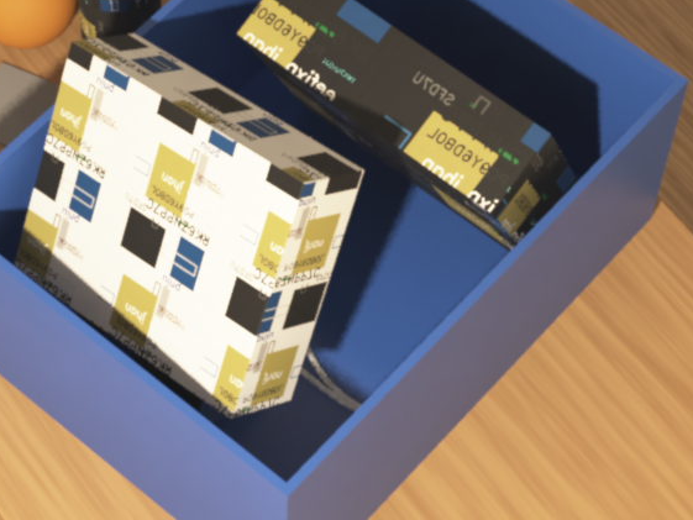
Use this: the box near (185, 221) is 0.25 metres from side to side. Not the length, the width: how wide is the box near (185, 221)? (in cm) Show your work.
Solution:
Real size: about 25.0 cm (your figure)
There's nothing to calculate: the width is 25.0 cm.
